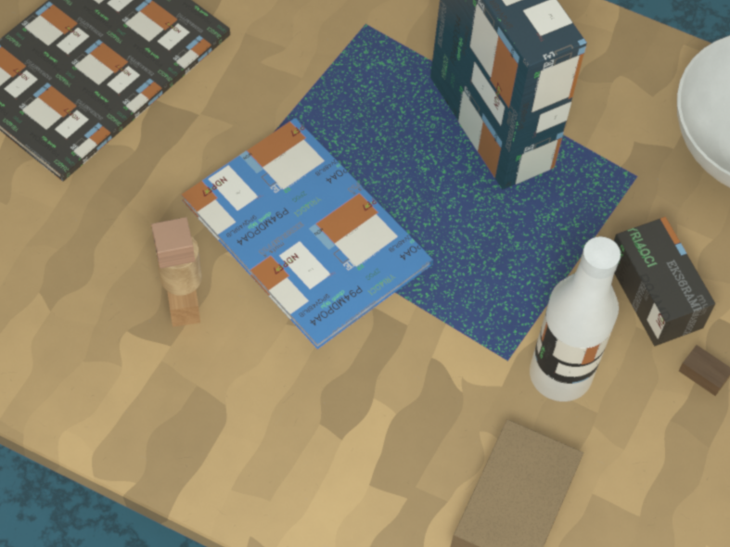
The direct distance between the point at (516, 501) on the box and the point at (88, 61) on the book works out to 0.6m.
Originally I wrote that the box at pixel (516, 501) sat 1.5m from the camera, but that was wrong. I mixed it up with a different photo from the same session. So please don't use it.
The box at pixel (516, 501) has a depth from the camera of 1.4m.
